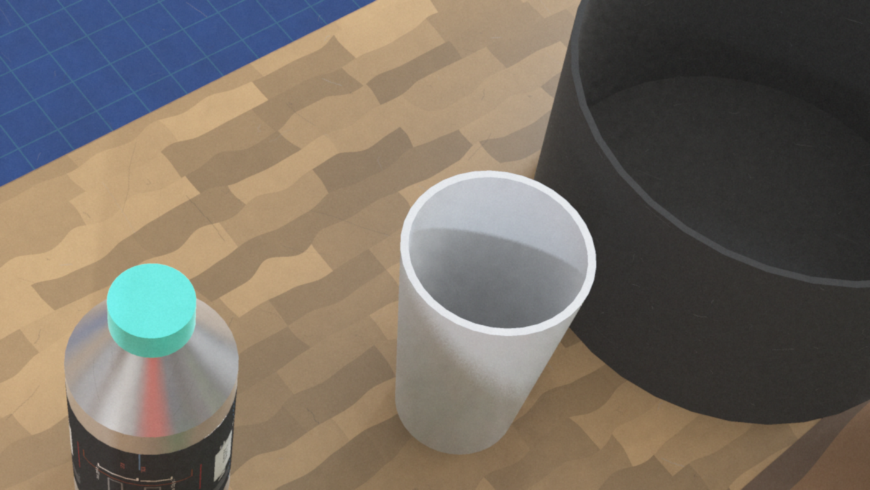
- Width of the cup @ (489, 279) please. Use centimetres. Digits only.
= 6.9
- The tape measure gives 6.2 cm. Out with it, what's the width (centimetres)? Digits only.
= 6.2
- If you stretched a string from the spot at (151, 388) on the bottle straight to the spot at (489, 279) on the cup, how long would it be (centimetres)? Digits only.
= 15
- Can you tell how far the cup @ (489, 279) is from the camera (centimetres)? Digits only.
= 63.9
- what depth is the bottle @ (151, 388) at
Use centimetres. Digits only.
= 54
